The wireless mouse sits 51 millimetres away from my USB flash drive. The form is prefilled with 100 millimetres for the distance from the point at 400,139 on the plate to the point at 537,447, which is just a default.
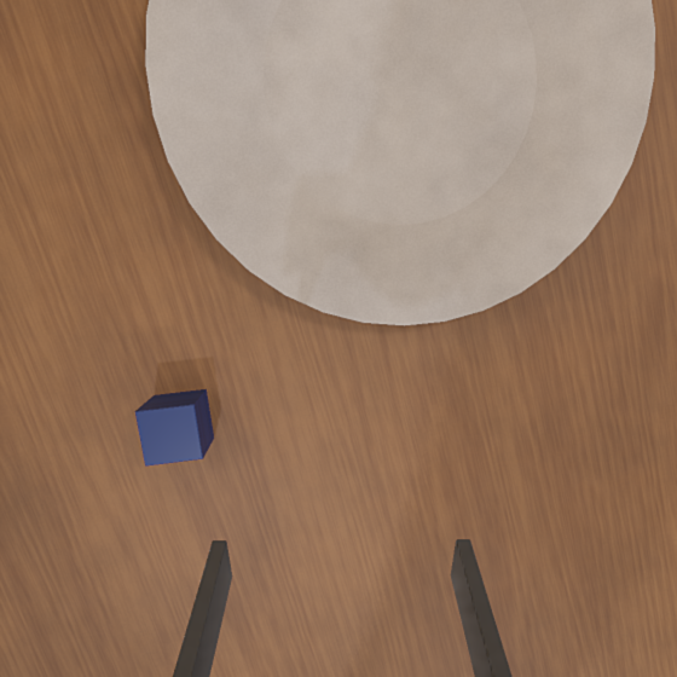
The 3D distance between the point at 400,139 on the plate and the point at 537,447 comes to 187 millimetres.
